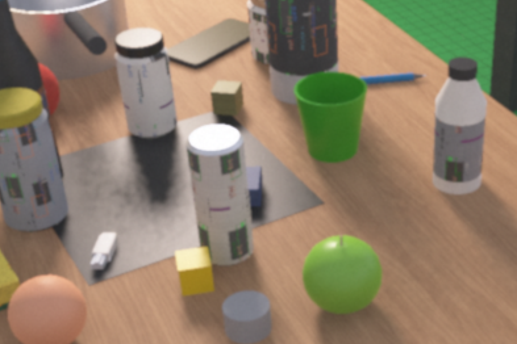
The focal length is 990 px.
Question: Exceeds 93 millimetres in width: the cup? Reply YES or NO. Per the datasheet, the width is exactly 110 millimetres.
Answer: YES

